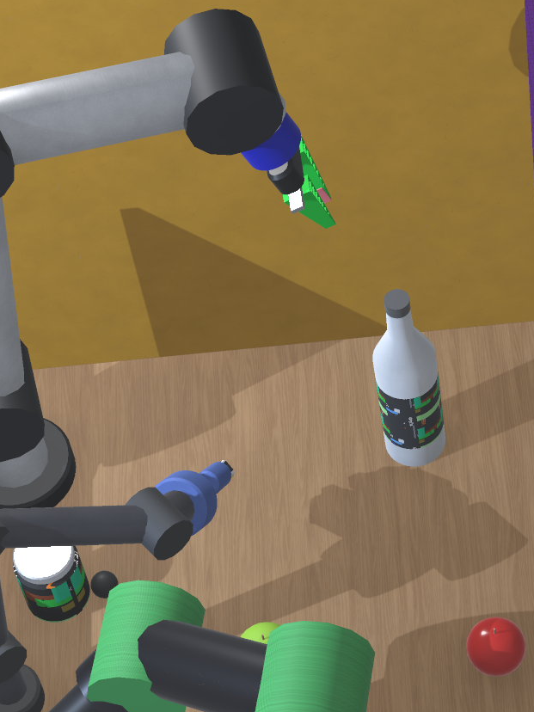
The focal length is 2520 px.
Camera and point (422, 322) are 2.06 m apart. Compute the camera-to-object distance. 2.06 m
